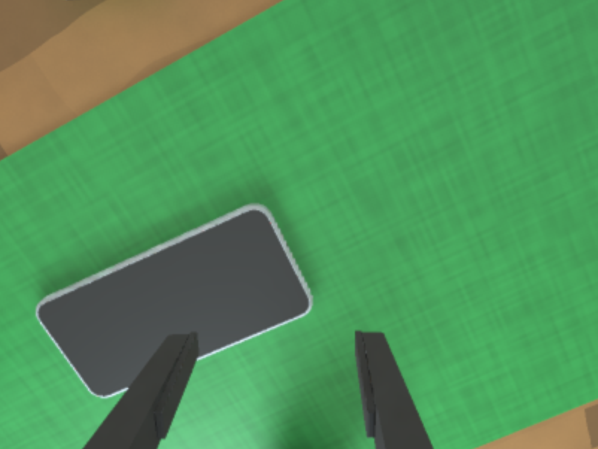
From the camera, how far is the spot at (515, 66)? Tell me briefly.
11.6 inches.
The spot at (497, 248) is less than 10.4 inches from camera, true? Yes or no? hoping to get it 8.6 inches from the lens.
no
